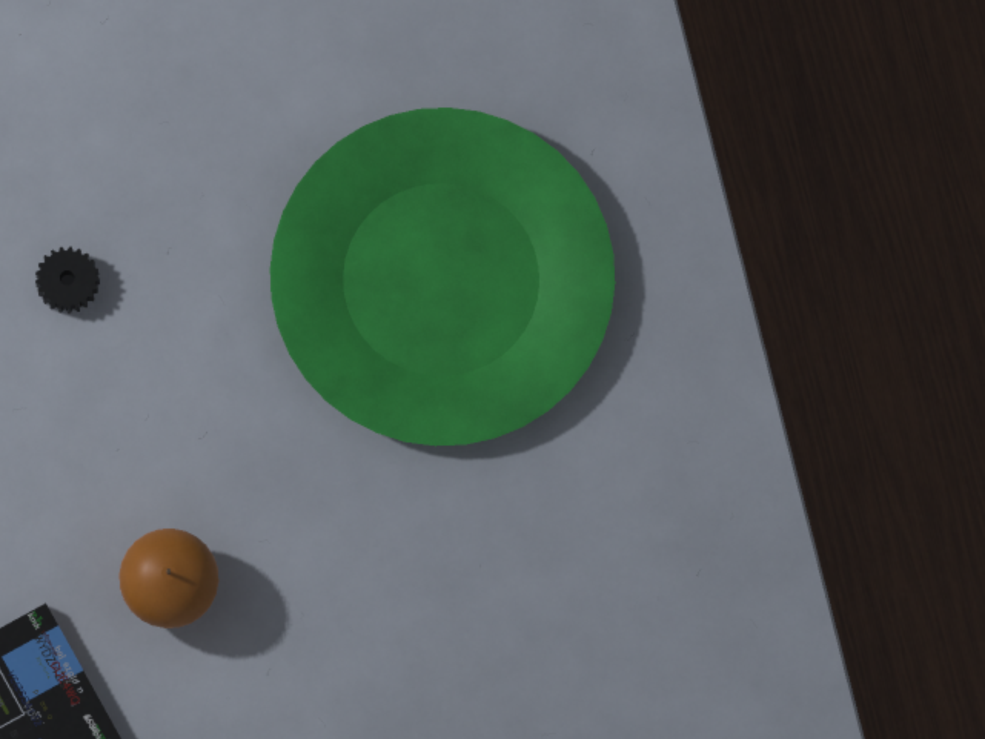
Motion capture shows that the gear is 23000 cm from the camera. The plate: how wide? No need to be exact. 21 cm
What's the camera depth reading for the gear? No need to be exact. It looks closer to 307 cm, so I'd double-check that 23000 cm.
